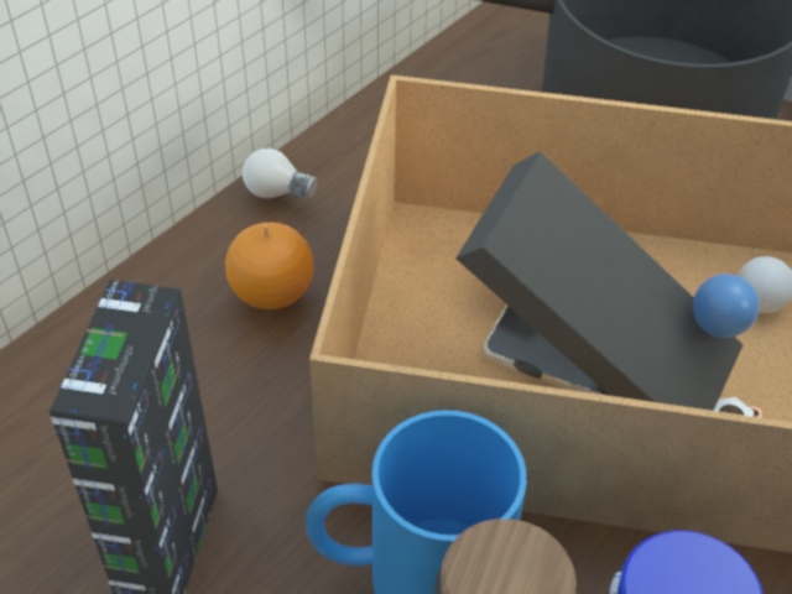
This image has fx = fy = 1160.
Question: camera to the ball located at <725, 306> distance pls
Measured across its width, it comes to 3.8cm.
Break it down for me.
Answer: Actual size ≈ 3.8 cm, as given
Endpoints: (693, 305), (757, 305)
Apparent size = 757 - 693 = 64 px
Distance = focal length * actual size / apparent size = 1160 * 3.8 / 64 = 68.9 cm
